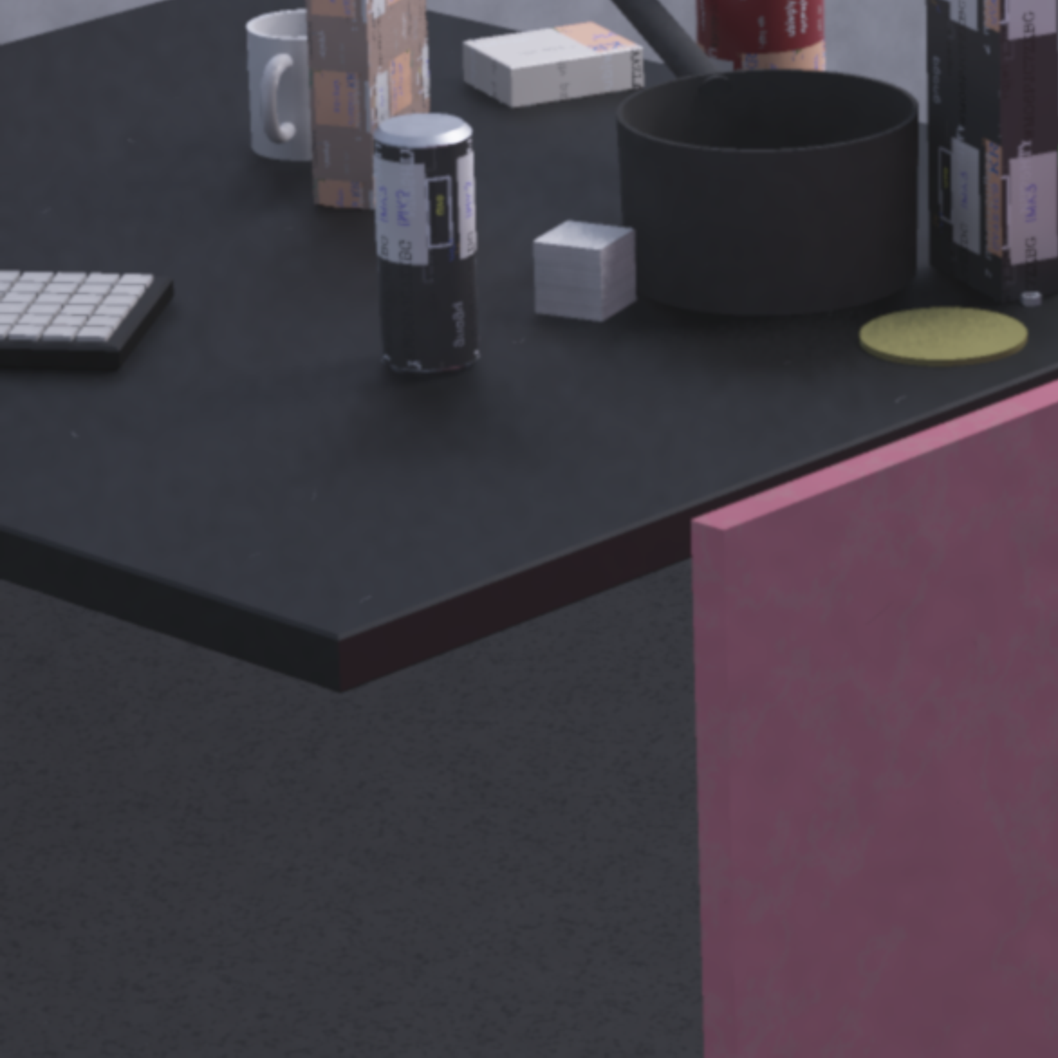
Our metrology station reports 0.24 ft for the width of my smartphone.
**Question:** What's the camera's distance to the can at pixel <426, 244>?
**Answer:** 10.9 ft.

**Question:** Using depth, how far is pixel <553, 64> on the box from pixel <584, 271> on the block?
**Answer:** 1.5 ft.

